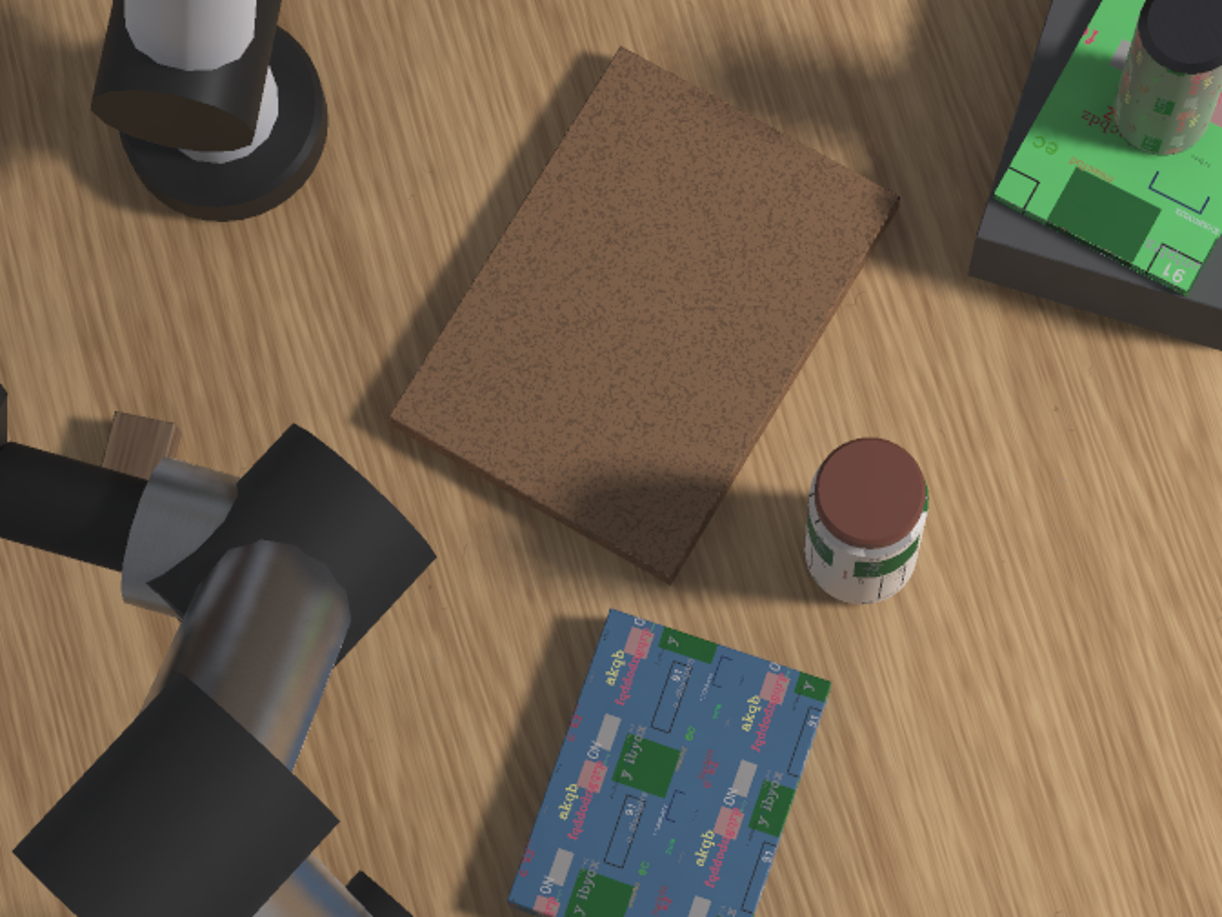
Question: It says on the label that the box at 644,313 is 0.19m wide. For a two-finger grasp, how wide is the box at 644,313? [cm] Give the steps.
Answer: Real size = 19.0 cm (your figure)
There's nothing to calculate: the width is 19.0 cm.
